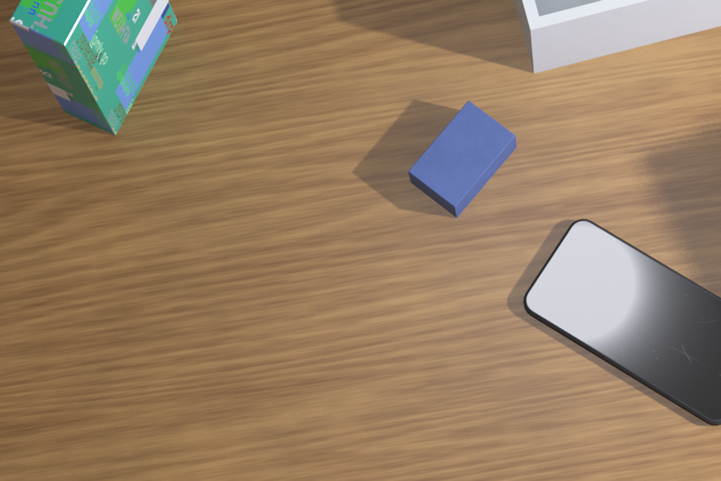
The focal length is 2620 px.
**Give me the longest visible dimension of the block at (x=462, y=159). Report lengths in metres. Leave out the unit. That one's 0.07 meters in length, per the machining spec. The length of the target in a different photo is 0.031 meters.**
0.07

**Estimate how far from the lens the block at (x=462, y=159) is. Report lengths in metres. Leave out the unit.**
1.82

